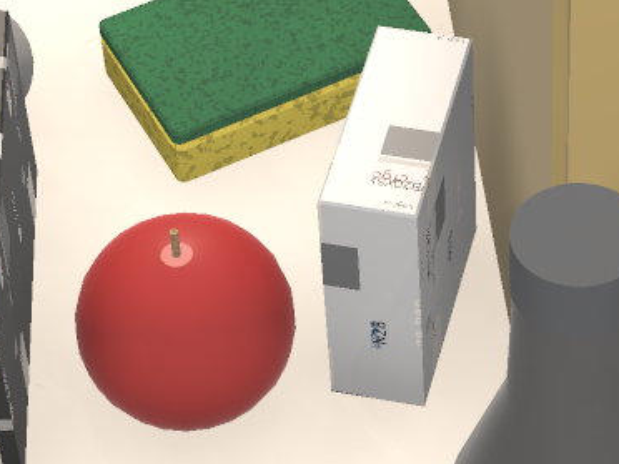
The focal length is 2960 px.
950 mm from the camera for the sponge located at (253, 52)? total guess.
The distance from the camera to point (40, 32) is 1021 mm.
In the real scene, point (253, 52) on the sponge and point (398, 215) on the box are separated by 151 mm, point to point.
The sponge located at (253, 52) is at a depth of 974 mm.
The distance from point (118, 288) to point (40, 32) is 180 mm.
